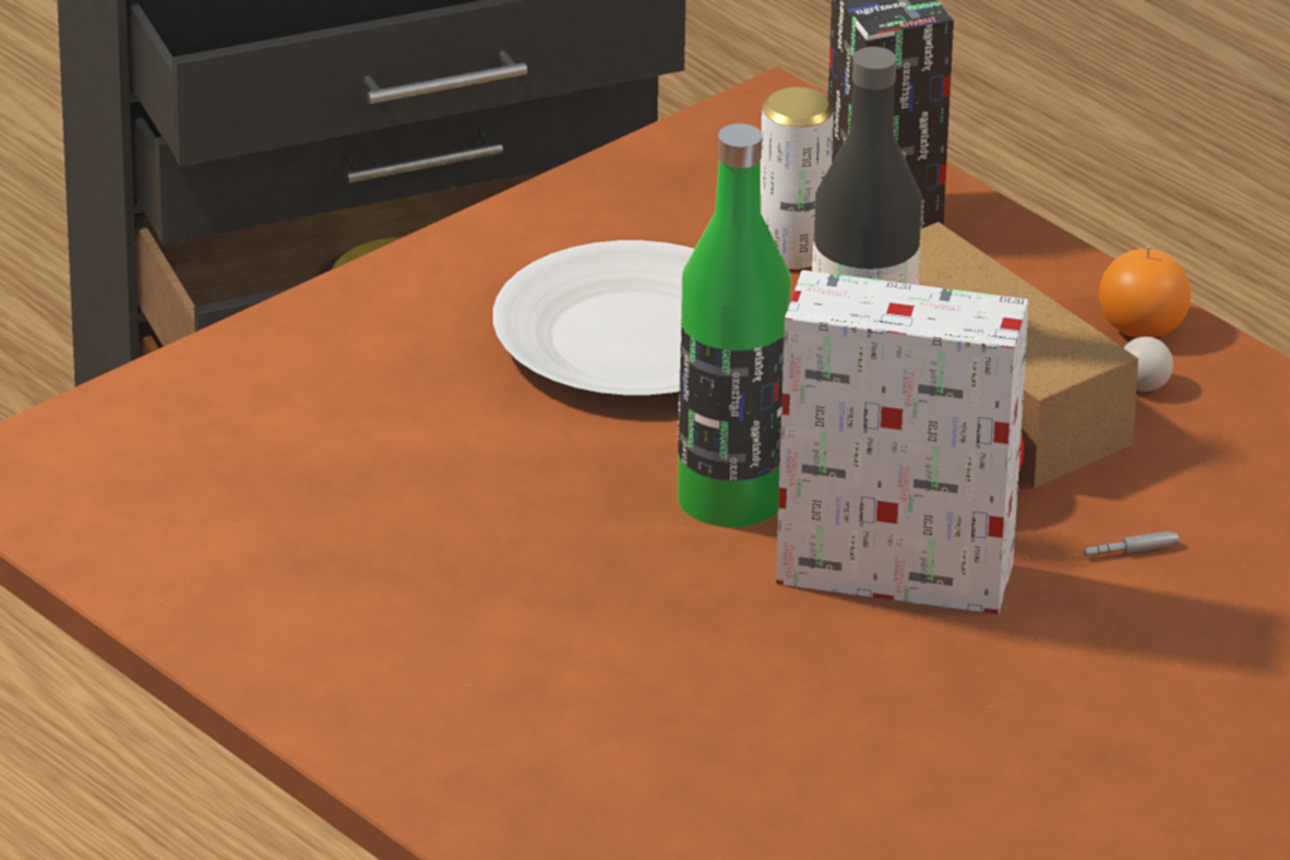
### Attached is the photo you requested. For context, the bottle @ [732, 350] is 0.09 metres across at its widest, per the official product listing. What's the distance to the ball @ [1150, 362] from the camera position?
5.56 metres.

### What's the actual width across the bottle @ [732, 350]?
0.09 metres.

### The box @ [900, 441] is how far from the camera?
5.21 metres.

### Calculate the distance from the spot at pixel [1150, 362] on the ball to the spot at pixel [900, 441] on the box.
0.43 metres.

